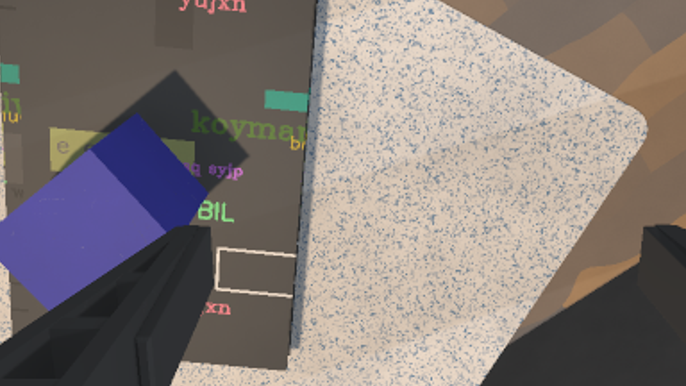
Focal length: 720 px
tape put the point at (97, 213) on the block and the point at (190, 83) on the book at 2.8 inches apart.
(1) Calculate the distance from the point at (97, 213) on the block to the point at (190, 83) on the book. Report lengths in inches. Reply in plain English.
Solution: I get 2.8 inches.
